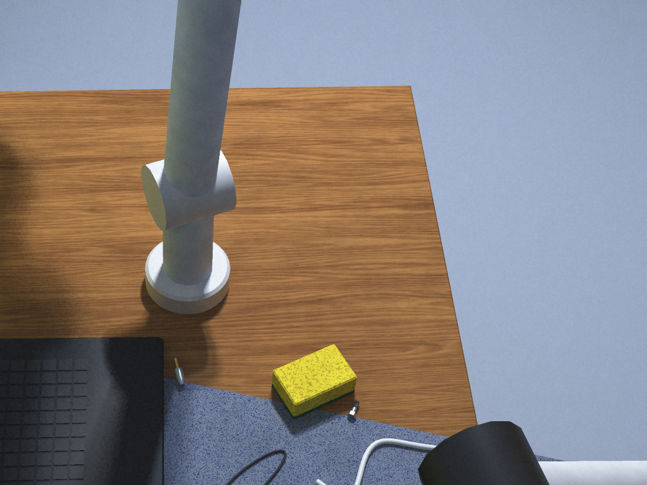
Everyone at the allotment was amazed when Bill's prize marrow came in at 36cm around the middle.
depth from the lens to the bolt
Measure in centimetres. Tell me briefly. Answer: I'd estimate 180cm.
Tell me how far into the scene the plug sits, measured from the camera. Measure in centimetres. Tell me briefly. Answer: The plug sits about 180cm away.
